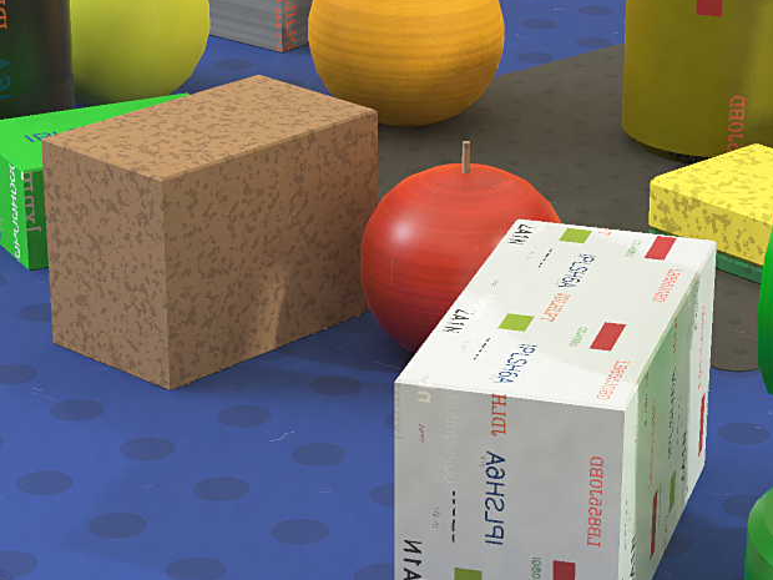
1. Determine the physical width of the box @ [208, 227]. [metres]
About 0.105 metres across.
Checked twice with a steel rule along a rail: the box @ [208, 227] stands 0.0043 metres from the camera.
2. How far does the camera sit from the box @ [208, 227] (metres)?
0.0043 metres can't be right. It looks like about 0.851 metres.
